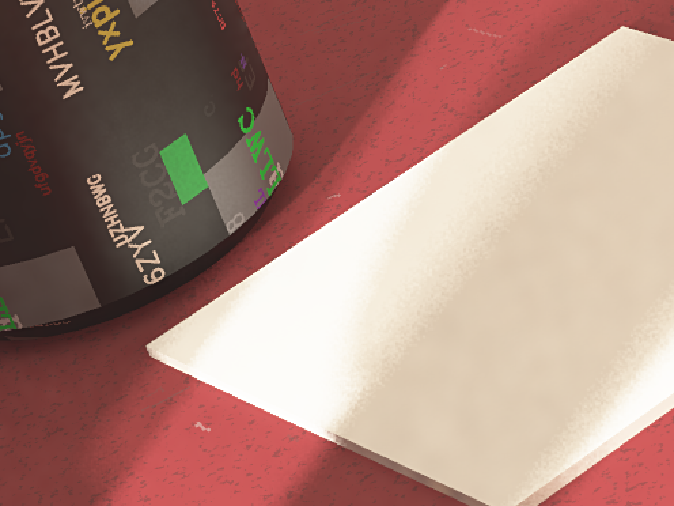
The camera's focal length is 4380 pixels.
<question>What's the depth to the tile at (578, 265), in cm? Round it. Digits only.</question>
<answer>72</answer>
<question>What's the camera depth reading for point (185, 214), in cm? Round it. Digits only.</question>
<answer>76</answer>
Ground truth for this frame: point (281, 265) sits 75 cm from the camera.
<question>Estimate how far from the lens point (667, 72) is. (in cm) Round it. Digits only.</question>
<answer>76</answer>
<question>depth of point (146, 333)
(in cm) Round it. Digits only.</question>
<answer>75</answer>
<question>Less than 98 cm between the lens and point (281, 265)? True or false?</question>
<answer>true</answer>
